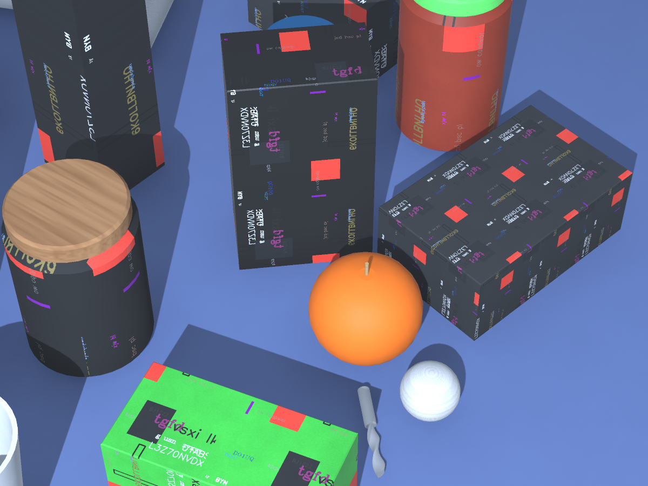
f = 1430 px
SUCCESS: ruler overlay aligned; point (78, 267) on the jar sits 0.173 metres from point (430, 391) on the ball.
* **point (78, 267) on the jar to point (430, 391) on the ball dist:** 0.173 metres.
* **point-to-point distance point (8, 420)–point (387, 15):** 0.356 metres.
